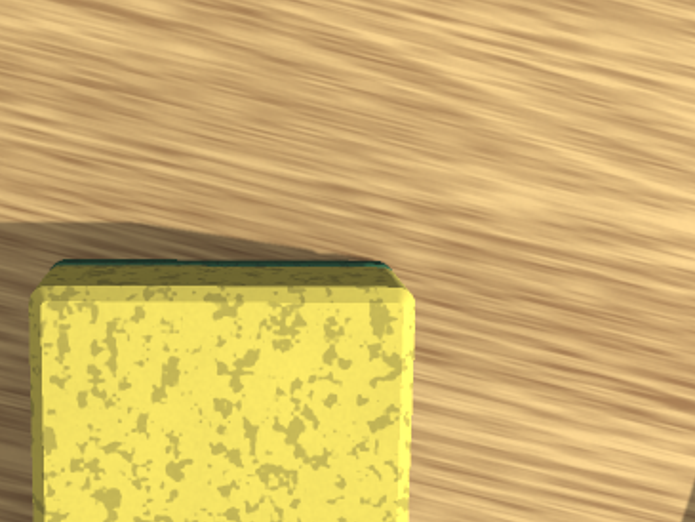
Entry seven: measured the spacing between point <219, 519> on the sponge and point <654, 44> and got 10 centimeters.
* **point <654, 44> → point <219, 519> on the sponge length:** 10 centimeters
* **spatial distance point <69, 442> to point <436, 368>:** 6 centimeters
